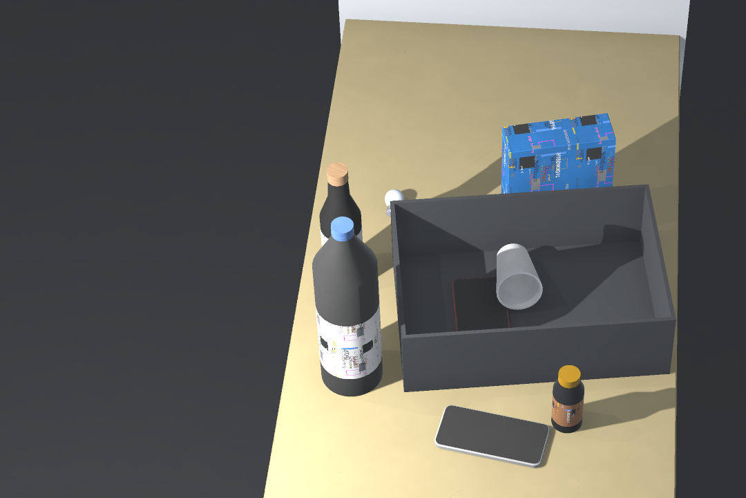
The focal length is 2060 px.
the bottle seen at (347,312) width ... 0.09 meters
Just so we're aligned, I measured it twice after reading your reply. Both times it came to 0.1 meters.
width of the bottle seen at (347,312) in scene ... 0.1 meters
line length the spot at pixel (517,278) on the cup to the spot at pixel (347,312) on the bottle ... 0.42 meters
